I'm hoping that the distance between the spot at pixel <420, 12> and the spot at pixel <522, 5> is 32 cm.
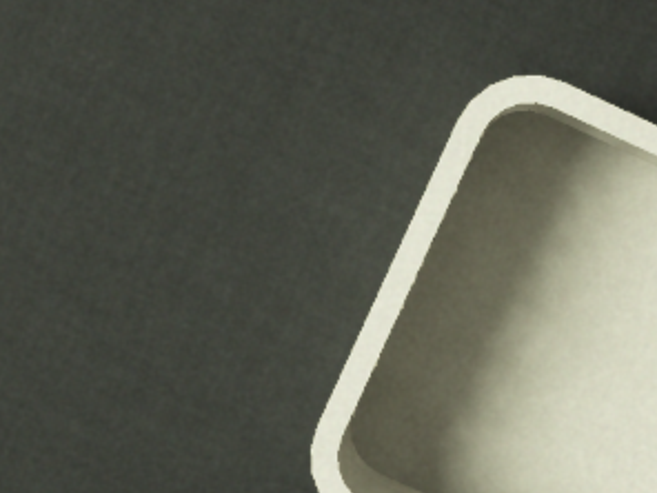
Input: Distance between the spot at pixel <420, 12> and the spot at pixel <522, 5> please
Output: About 2.1 cm.
